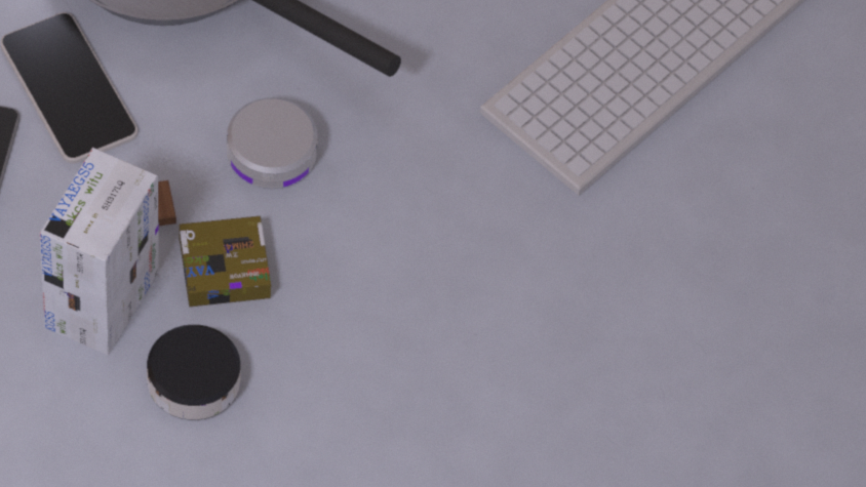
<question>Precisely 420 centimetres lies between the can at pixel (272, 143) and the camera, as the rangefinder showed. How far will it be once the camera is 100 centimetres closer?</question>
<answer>320 centimetres</answer>
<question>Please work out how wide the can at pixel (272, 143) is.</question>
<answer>9 centimetres</answer>
